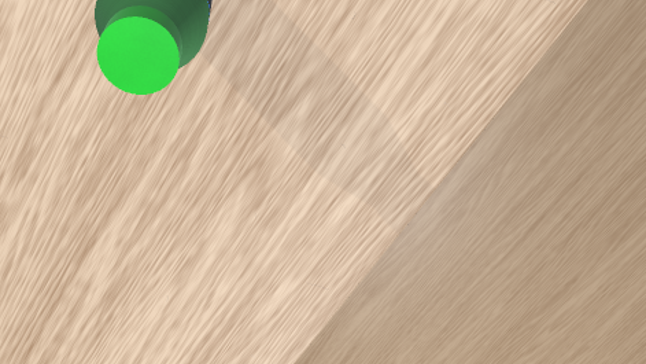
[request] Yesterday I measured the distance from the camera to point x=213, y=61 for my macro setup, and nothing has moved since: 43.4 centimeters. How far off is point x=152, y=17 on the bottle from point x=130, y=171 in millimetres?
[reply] Around 201 mm.
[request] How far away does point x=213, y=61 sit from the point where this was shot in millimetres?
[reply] 434 mm.
